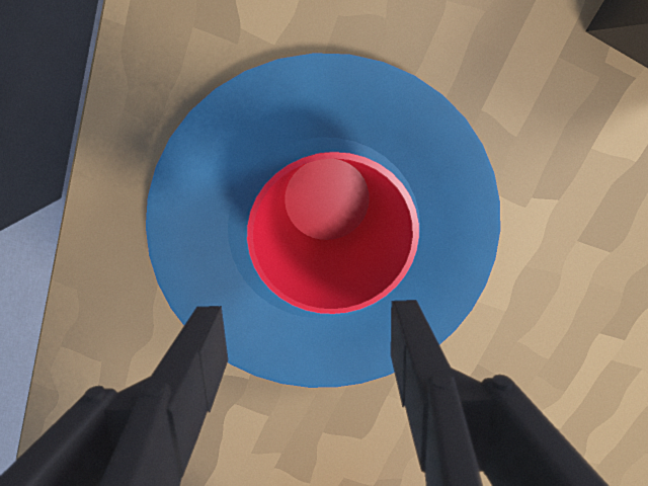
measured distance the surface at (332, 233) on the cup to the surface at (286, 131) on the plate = 3 inches.
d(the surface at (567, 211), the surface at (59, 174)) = 43.4 inches.
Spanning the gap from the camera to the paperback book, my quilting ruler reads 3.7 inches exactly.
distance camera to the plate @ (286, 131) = 11.5 inches.
